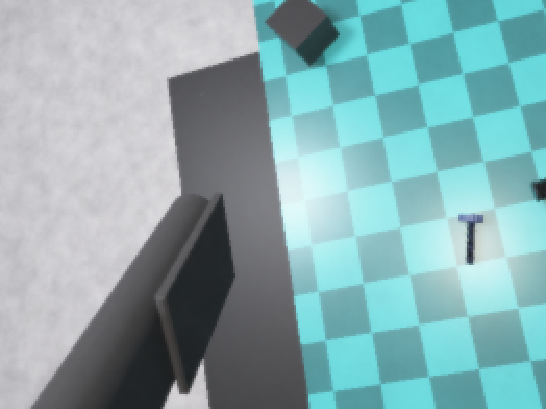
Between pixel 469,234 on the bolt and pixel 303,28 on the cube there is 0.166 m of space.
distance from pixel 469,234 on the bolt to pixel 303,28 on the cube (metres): 0.166
